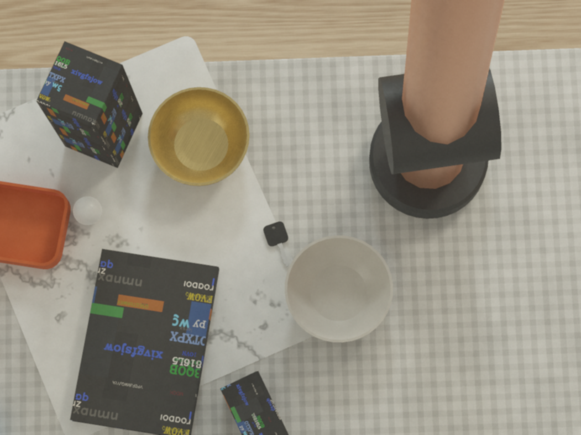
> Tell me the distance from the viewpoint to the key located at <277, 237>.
Roughly 6.2 feet
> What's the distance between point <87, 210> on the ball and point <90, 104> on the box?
Roughly 0.6 feet
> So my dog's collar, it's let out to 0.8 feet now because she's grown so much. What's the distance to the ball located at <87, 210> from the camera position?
Roughly 6.1 feet
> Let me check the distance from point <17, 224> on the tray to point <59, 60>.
Roughly 0.8 feet
